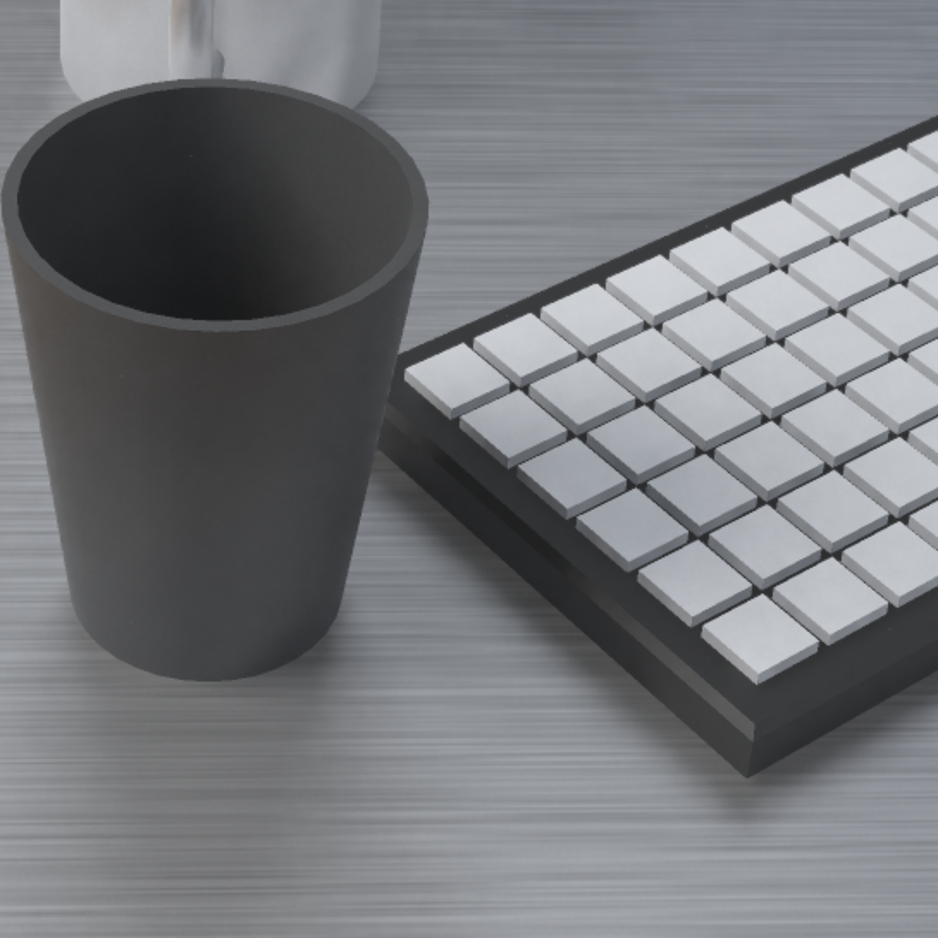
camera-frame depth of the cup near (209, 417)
568mm
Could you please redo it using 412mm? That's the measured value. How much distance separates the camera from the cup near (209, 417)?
412mm
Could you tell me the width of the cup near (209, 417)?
50mm
